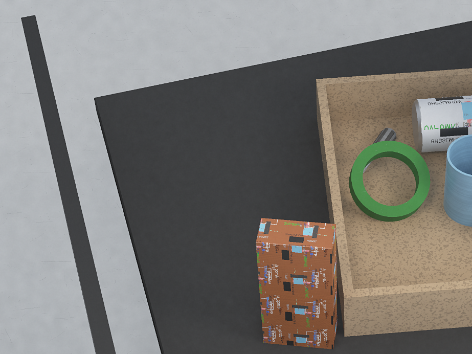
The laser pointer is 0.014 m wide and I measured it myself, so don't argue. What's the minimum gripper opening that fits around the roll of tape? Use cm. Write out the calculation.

Distance from the camera ≈ 179.5 cm
Opposite edges: (355, 161), (423, 200)
Size in the image = √((423 - 355)² + (200 - 161)²) = 78 px
Focal length ≈ 1350 px
Actual size = distance from the camera × size in the image / focal length = 179.5 × 78 / 1350 = 10.4 cm
